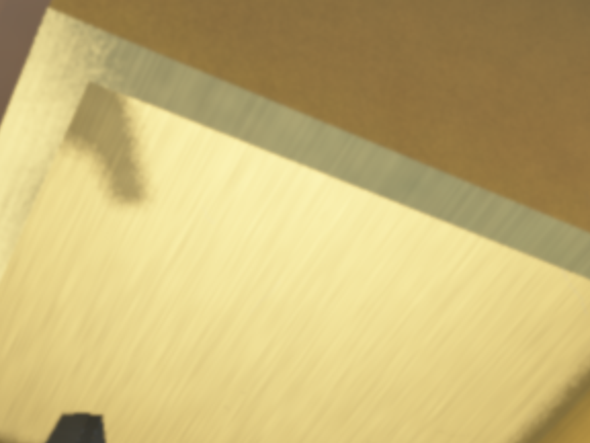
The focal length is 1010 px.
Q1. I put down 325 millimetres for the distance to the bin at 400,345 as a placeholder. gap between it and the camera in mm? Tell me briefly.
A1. About 253 millimetres.

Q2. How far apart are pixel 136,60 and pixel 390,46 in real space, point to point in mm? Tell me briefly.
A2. 38 millimetres

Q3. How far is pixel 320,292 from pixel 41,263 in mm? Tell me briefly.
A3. ~64 millimetres

